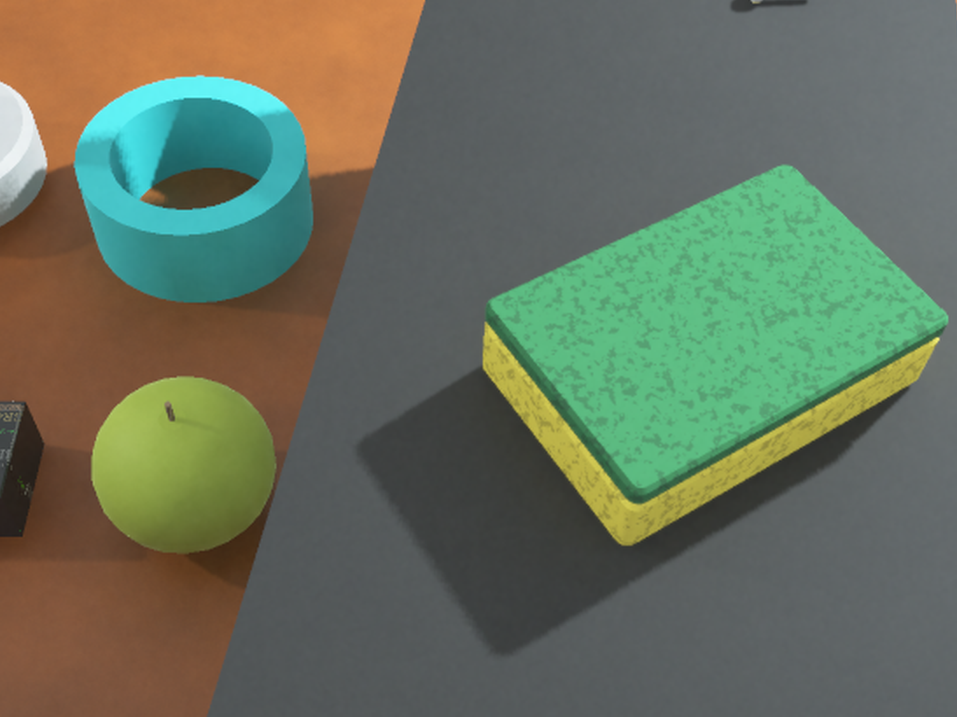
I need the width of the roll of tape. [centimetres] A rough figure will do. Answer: 10 cm
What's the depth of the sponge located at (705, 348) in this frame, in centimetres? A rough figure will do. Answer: 28 cm
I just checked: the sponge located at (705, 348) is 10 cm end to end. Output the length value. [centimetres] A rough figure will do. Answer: 10 cm
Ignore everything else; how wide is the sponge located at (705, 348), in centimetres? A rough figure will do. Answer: 7 cm
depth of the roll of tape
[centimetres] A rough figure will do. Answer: 67 cm
